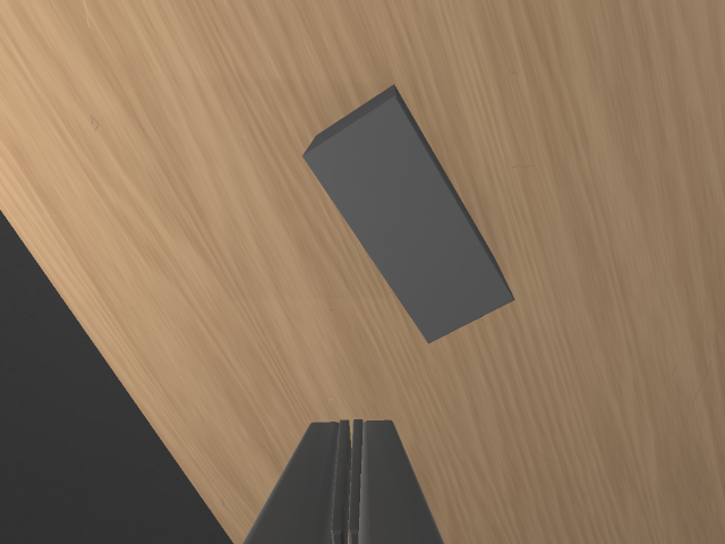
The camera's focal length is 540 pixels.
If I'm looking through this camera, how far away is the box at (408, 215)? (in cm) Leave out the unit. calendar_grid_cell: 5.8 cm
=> 27.3
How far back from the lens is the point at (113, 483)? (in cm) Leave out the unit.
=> 140.6
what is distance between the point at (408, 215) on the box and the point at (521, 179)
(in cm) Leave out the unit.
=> 9.3
